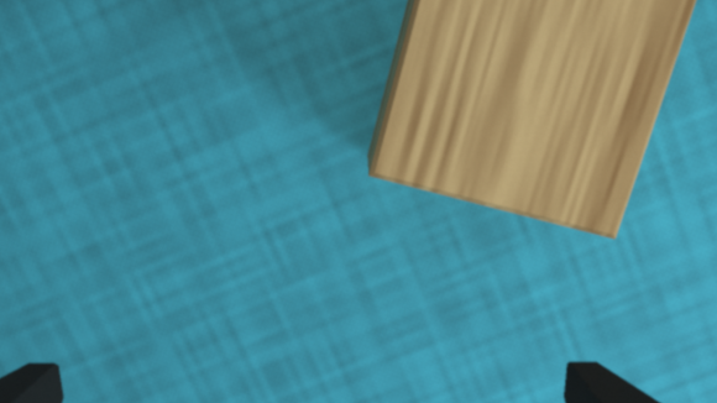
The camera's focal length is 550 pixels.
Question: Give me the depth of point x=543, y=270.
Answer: roughly 17.7 cm

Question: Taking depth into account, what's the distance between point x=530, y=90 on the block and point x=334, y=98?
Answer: roughly 7.1 cm

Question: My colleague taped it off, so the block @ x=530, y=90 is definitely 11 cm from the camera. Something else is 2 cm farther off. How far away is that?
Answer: 13 cm

